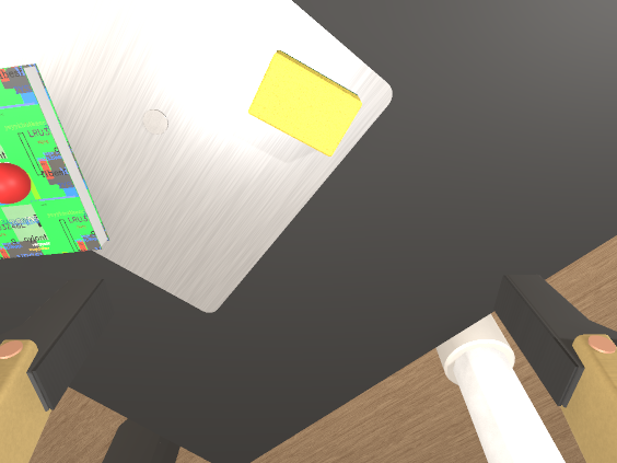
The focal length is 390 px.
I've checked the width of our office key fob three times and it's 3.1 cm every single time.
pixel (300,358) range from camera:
54.6 cm
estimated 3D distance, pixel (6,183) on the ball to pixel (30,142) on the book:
4.6 cm
